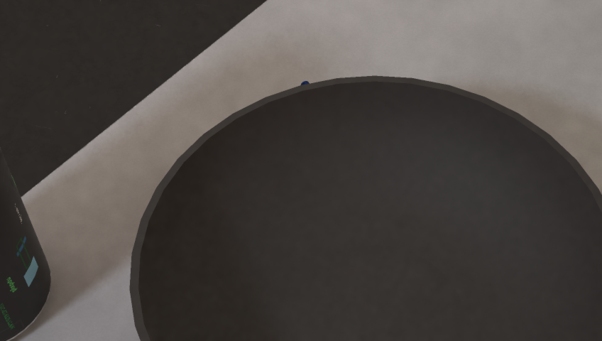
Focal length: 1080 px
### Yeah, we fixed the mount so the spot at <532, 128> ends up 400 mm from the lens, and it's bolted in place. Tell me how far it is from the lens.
From what you told me, 400 mm.

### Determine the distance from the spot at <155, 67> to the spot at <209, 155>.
1135 mm

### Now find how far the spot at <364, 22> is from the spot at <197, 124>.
97 mm

